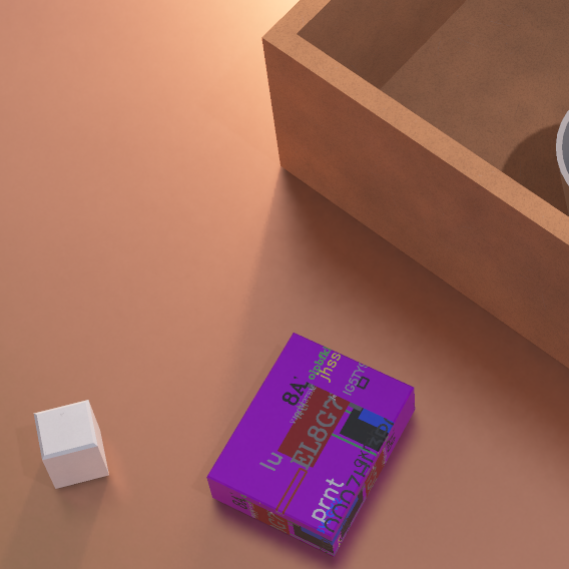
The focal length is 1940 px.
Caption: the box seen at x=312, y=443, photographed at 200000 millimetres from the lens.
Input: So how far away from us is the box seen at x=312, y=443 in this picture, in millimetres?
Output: 200000 millimetres can't be right. It looks like about 929 millimetres.
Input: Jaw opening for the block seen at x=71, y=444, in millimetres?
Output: 28 millimetres
